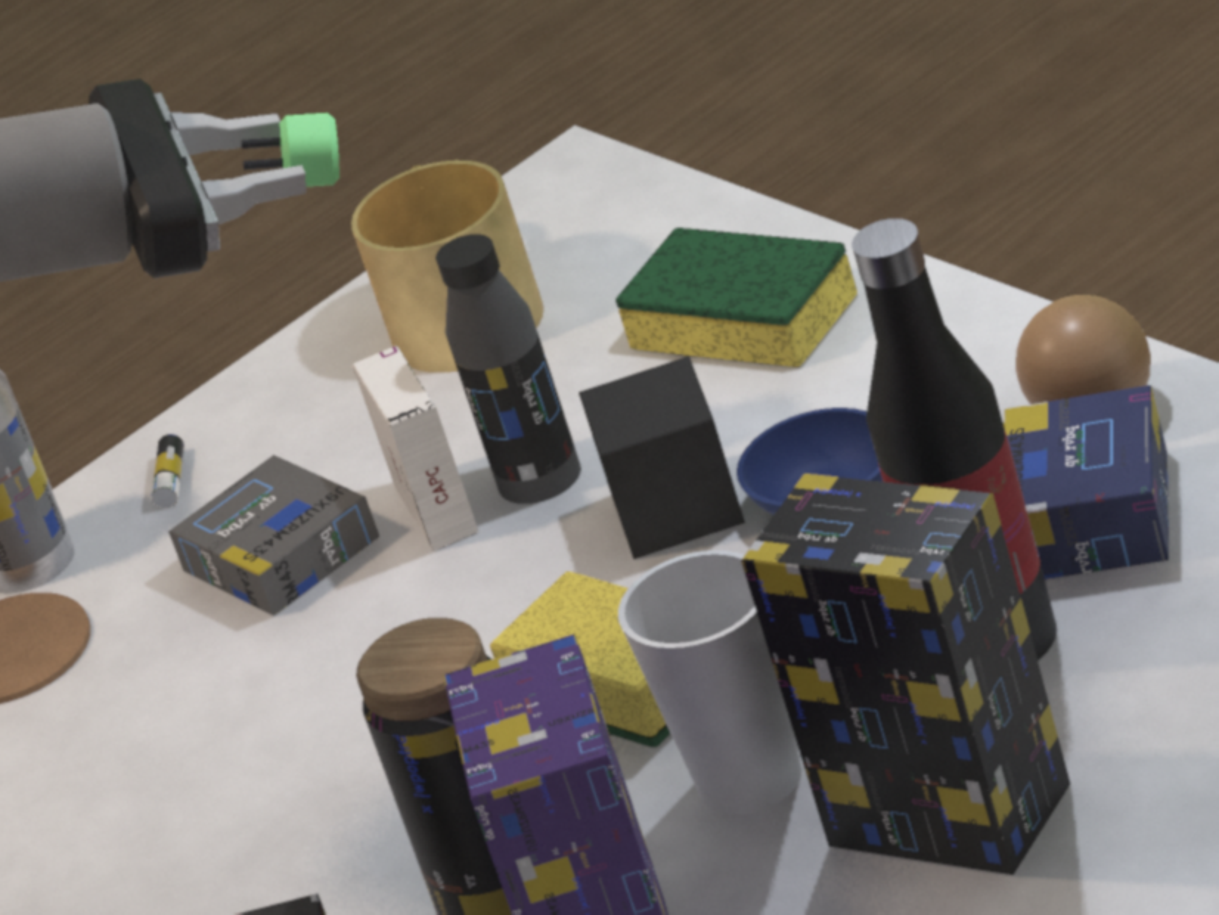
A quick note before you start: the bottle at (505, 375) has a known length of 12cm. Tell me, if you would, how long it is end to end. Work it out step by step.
Actual size = 12.0 cm (as stated)
No estimate is needed, so the answer is 12.0 cm.
